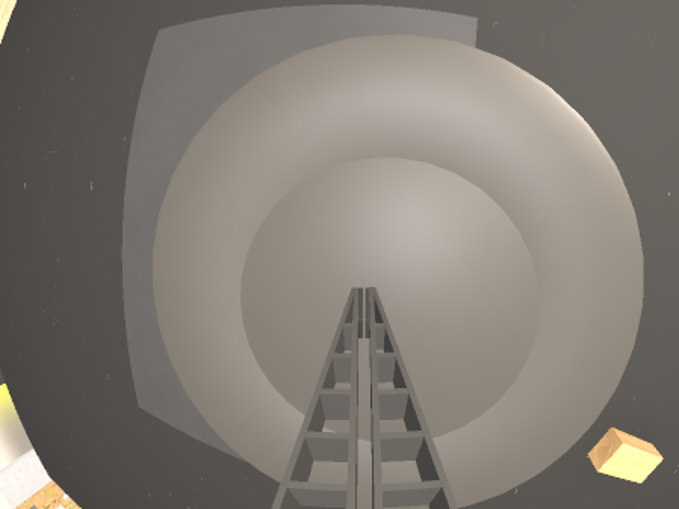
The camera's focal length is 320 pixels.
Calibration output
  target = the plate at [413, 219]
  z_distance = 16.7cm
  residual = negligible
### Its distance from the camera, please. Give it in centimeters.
16.7cm

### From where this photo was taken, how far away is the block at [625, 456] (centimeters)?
13.2cm

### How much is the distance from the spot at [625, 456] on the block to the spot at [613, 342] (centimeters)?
11cm

